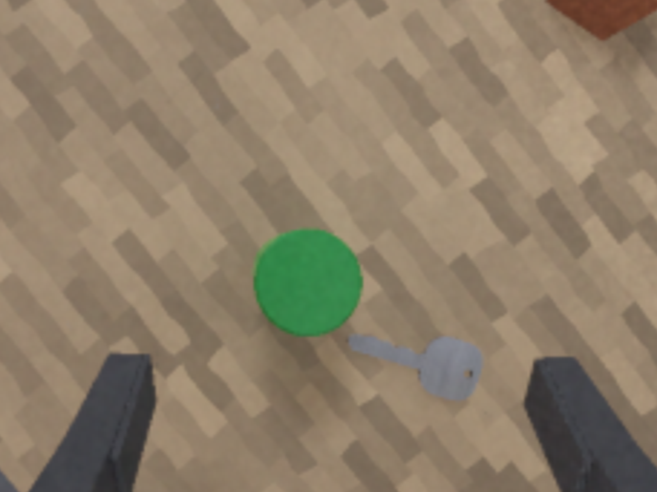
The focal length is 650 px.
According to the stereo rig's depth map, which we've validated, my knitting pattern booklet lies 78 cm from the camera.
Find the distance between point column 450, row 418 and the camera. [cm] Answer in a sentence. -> The depth is 28 cm.
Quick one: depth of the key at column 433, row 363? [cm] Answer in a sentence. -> It's about 27.6 cm away.
